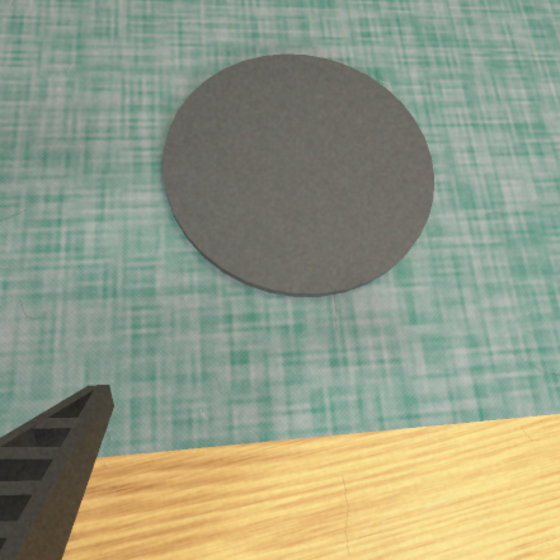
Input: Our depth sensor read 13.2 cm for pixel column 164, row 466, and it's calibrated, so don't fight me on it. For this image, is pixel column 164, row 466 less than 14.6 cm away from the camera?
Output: Yep.
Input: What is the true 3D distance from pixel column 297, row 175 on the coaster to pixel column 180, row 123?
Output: I get 3.9 cm.
